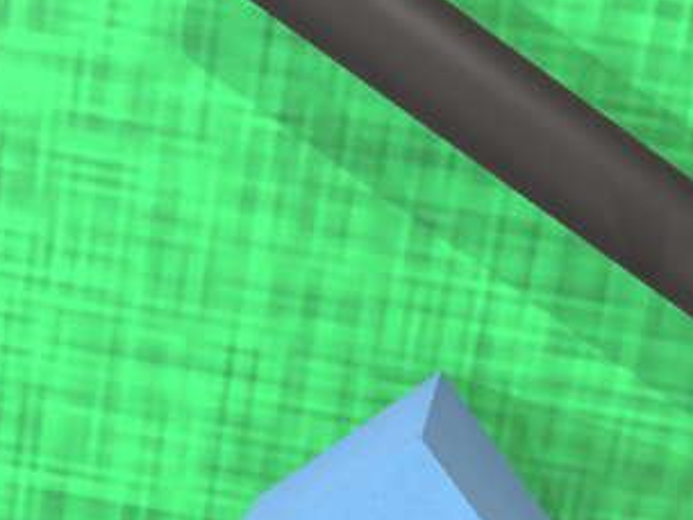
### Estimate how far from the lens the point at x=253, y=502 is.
0.212 metres

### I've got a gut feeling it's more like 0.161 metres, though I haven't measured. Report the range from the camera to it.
0.212 metres

